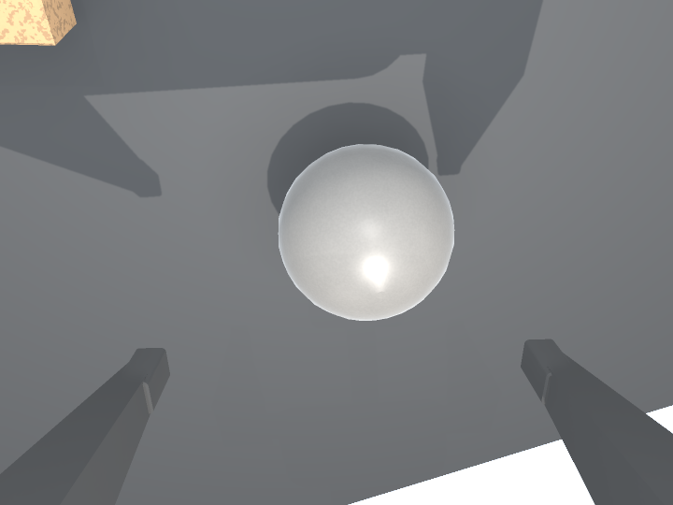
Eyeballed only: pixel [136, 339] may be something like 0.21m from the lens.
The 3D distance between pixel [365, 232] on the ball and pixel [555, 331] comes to 0.2m.
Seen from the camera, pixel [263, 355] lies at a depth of 0.28m.
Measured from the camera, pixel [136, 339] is 0.26m away.
